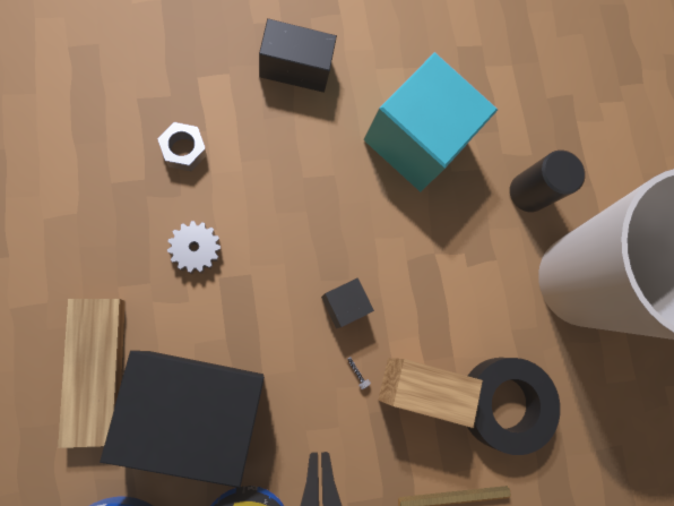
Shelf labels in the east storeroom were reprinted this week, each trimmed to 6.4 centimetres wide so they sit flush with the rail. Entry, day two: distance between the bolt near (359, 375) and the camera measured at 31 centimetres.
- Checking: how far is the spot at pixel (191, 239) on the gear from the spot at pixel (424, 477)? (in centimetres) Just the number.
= 18.7
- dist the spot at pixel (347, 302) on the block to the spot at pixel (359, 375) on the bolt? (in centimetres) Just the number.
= 4.4
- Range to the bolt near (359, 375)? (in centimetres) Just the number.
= 31
